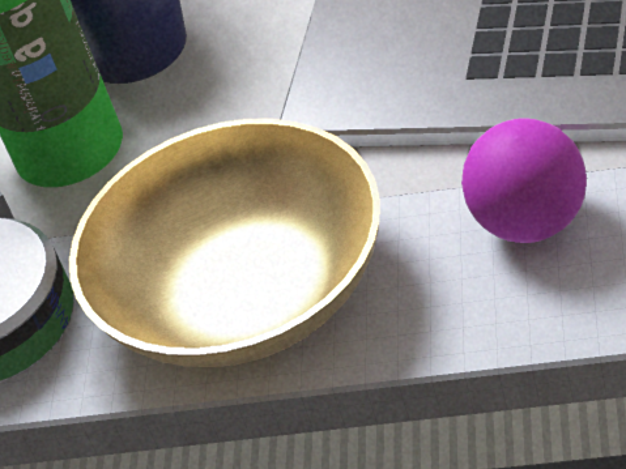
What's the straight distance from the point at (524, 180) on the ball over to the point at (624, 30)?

14.6 centimeters.

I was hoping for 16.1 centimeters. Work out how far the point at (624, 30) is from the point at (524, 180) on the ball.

14.6 centimeters.

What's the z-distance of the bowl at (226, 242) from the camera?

89.9 centimeters.

